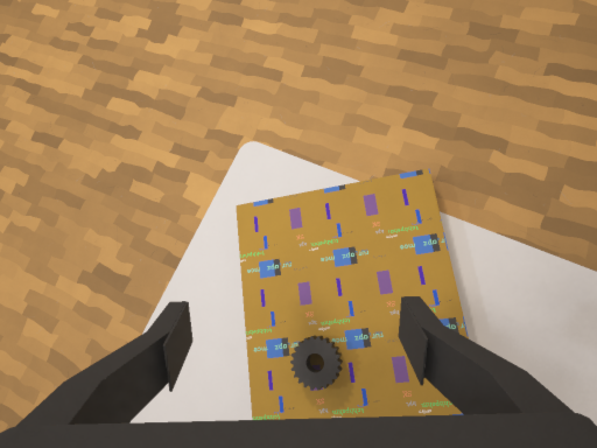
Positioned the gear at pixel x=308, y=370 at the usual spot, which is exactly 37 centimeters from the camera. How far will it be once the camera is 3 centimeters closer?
34 centimeters

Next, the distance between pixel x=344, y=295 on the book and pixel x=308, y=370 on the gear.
8.4 centimeters

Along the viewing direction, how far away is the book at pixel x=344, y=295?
40 centimeters

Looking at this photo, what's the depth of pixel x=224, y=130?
52.1 centimeters

